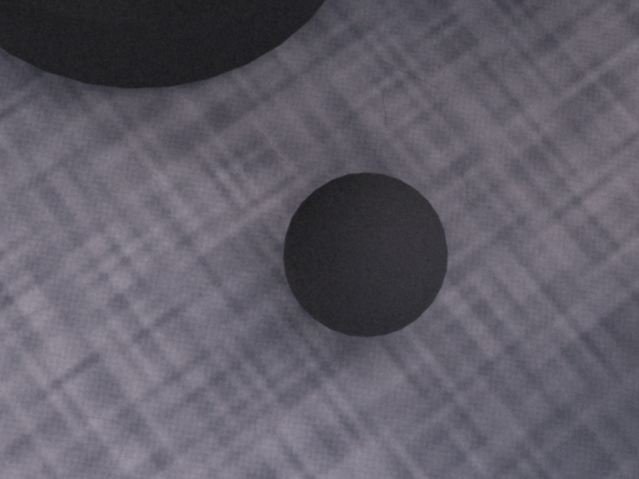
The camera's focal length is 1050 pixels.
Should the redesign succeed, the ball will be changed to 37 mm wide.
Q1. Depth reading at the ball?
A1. 253 mm

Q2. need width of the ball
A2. 41 mm

